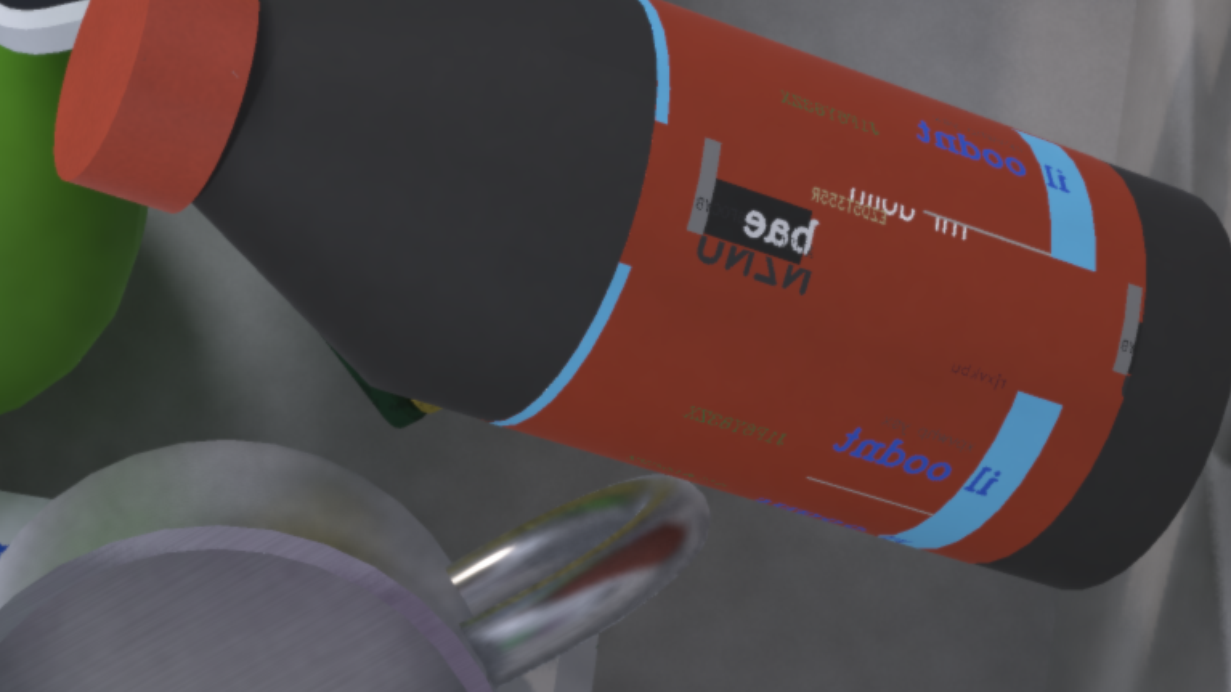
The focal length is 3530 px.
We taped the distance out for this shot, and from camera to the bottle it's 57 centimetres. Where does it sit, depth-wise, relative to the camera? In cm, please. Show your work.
Depth ~ 57.0 cm, as given
No estimate is needed, so the answer is 57.0 cm.
